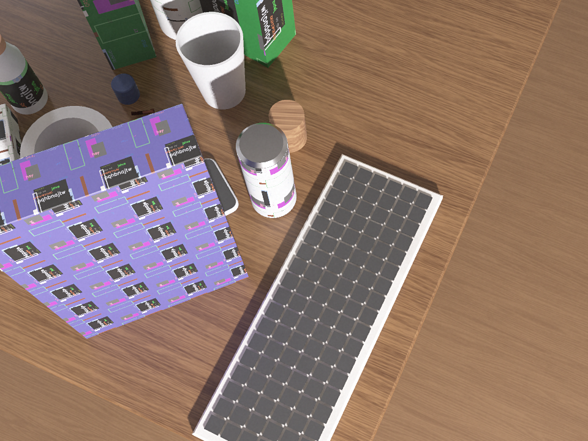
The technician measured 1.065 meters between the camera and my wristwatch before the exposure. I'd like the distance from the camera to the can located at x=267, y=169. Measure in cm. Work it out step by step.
True size ≈ 5.0 cm
Opposite edges: (243, 175), (291, 165)
Apparent size = sqrt((291 - 243)^2 + (175 - 165)^2) = 49 px
Focal length ≈ 780 px
Distance from the camera = focal length * true size / apparent size = 780 * 5.0 / 49 = 79.6 cm
